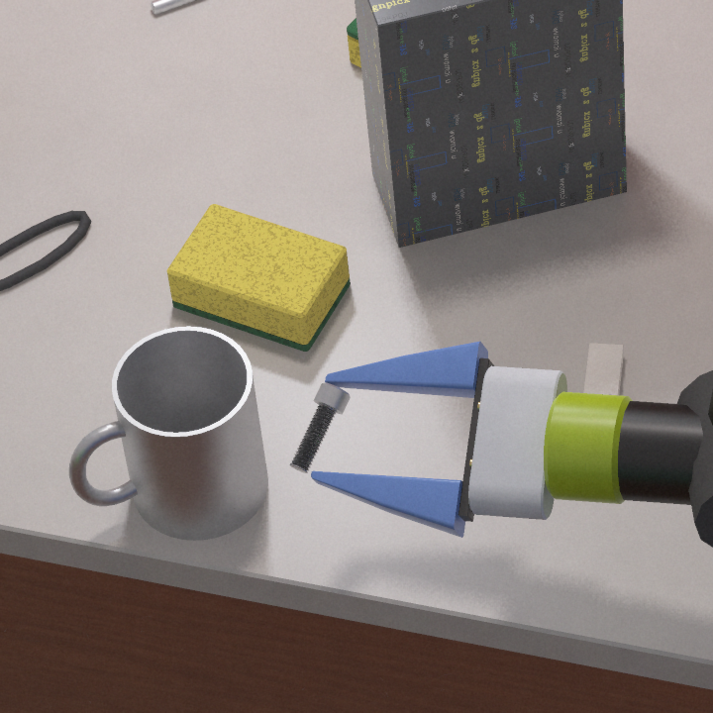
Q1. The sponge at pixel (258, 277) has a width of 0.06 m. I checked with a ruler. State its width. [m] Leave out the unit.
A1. 0.06

